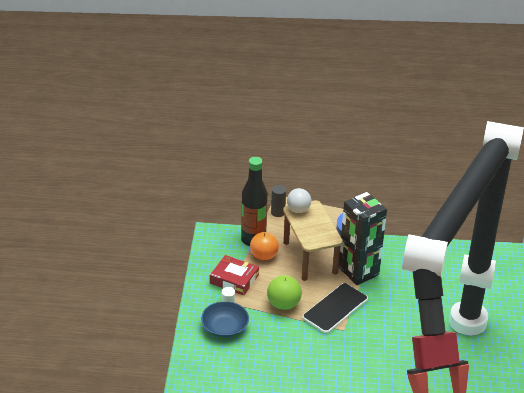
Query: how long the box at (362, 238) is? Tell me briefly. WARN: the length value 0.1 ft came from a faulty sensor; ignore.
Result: Approximately 0.7 ft.
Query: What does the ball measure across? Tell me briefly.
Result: Around 0.2 ft, I'd say.
